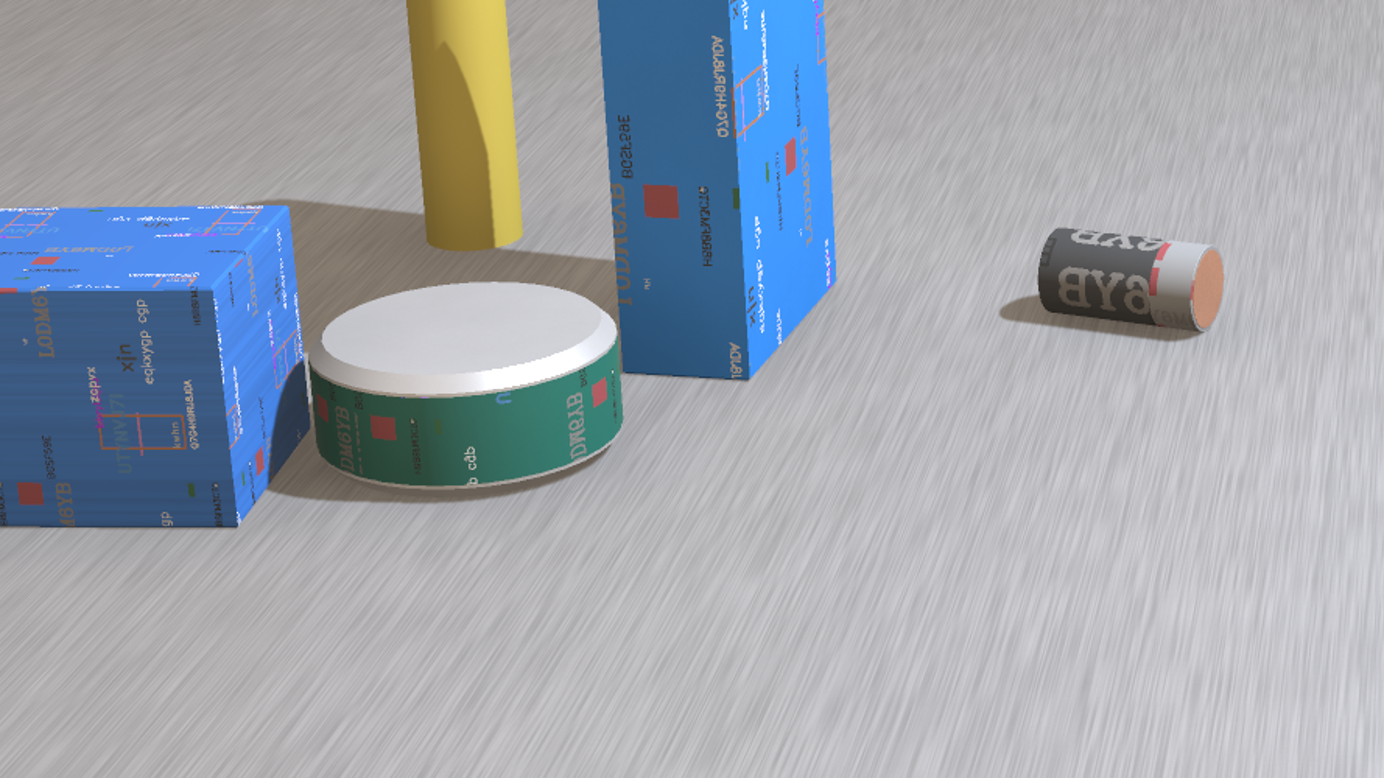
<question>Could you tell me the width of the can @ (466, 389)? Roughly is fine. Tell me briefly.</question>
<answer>Just about 8 centimeters.</answer>
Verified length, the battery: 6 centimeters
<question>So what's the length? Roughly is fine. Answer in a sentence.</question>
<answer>That's given as 6 centimeters.</answer>
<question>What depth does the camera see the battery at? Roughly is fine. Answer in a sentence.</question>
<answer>That's 103 centimeters.</answer>
